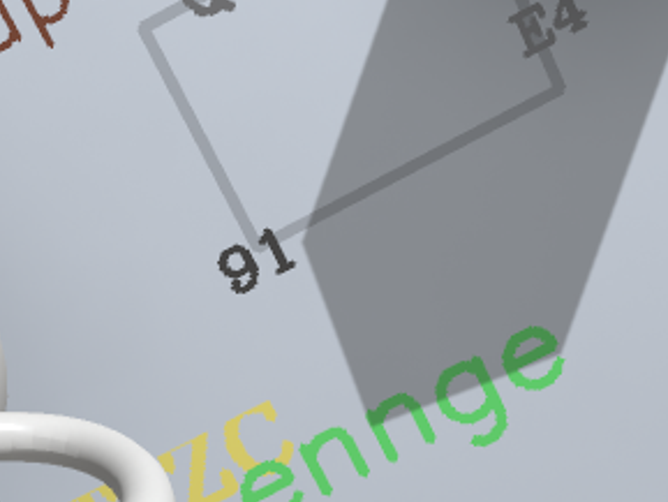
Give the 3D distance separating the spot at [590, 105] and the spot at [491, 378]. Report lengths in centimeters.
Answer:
6.4
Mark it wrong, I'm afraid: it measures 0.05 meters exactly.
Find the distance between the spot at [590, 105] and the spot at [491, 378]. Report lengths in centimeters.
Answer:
5
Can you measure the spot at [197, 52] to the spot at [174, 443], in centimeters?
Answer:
6.8
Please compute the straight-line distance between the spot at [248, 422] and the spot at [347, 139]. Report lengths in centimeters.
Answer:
5.2
